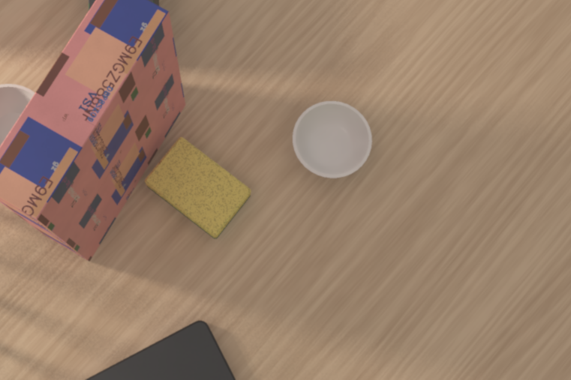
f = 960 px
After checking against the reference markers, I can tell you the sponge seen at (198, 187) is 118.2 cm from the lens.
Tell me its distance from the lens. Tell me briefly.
The camera is 118.2 cm from the sponge seen at (198, 187).
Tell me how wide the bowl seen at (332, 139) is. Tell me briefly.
9.8 cm
